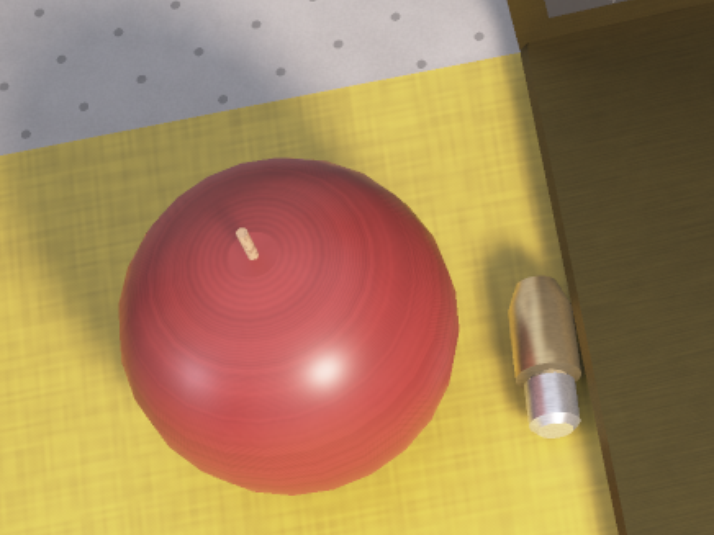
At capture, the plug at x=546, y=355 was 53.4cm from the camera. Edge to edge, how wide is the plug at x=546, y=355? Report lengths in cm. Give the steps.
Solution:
Depth ≈ 53.4 cm (as stated)
Endpoints: (514, 361), (576, 352)
Size in the image = √((576 - 514)² + (361 - 352)²) = 63 px
Focal length ≈ 2600 px
Physical size = depth × size in the image / focal length = 53.4 × 63 / 2600 = 1.3 cm
